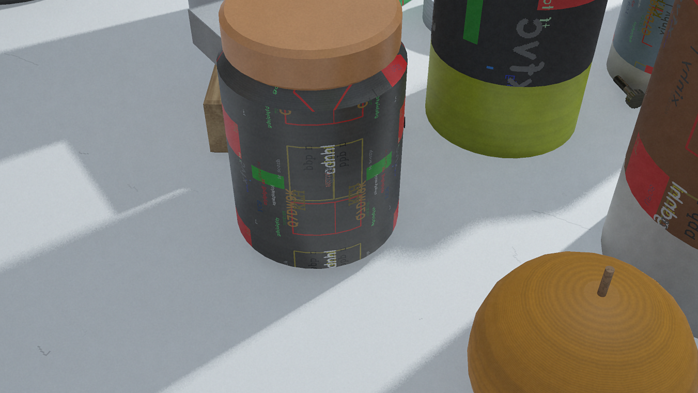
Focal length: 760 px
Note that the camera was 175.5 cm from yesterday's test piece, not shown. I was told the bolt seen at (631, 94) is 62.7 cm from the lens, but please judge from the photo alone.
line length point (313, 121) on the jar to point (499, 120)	12.4 cm
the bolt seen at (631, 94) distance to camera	38.1 cm
